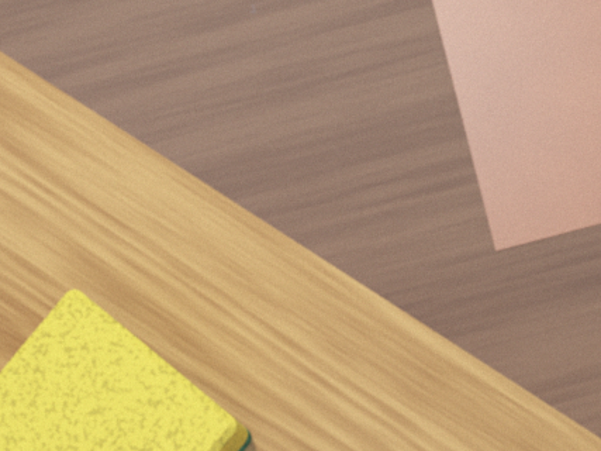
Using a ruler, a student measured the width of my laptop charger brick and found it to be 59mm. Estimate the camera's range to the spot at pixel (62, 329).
862mm.

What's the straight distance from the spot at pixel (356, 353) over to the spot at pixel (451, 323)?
408mm.

